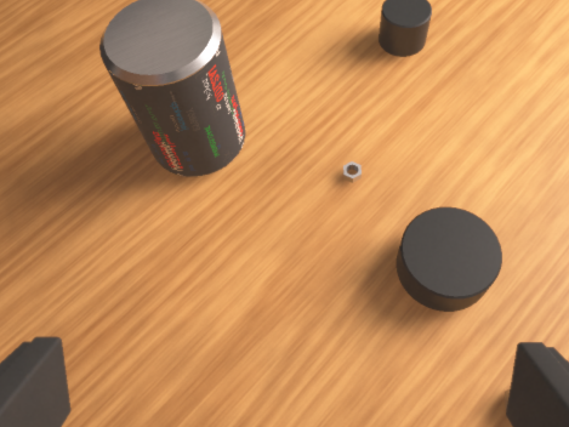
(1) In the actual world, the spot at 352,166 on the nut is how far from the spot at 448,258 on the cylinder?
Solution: 4.1 inches
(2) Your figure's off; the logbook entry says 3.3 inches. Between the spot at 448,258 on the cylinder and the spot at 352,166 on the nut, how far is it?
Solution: 3.3 inches
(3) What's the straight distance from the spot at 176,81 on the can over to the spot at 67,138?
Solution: 5.2 inches
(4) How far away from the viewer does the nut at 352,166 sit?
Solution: 12.4 inches
